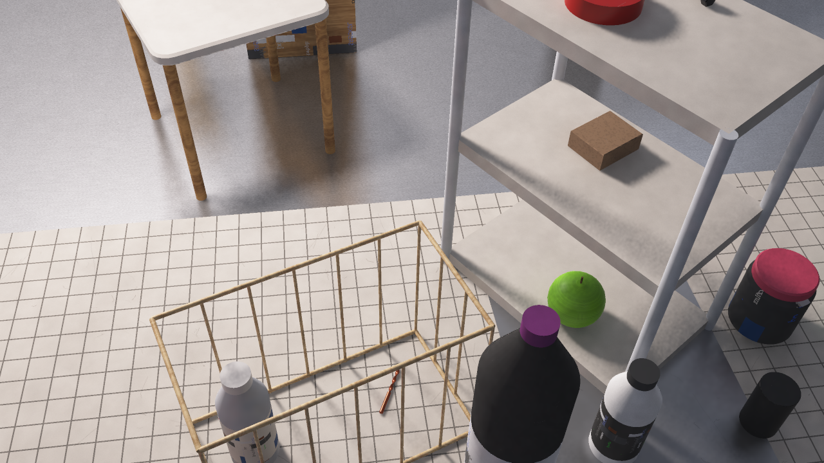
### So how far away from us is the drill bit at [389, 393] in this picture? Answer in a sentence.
The range from the camera to the drill bit at [389, 393] is 93.3 centimeters.

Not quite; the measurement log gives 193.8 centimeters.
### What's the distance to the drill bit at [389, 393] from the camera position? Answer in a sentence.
The scene depth at the drill bit at [389, 393] is 193.8 centimeters.

